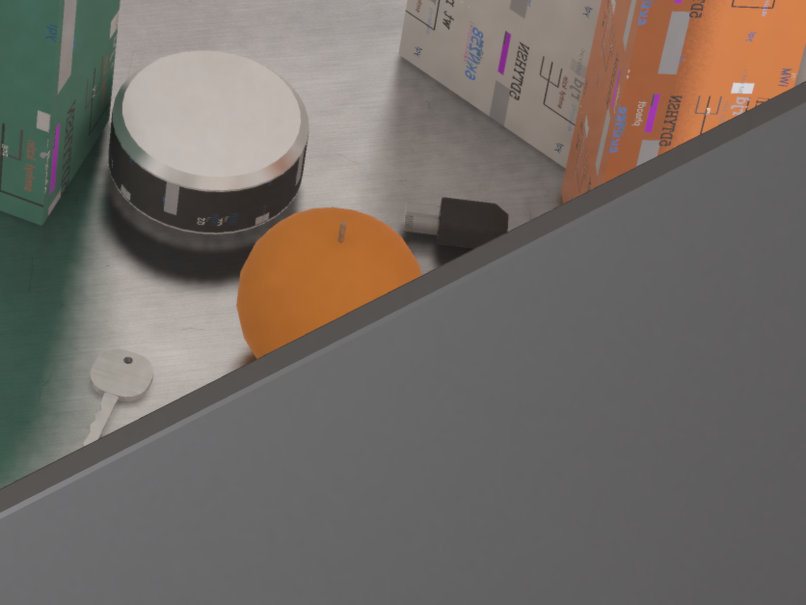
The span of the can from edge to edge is 0.3 feet.
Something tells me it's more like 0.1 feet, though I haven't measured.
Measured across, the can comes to 0.3 feet.
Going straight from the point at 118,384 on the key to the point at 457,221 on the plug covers 0.6 feet.
